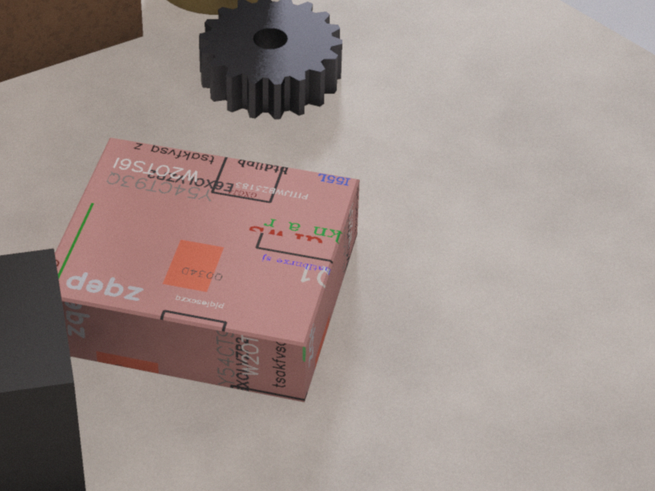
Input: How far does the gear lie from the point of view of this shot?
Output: 25.7 inches.
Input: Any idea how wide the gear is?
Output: 2 inches.
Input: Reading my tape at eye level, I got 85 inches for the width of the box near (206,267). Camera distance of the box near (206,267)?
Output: 22.2 inches.
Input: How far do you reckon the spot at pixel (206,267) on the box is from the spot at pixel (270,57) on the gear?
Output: 4.6 inches.
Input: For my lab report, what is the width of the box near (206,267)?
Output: 85 inches can't be right. It looks like about 3.4 inches.
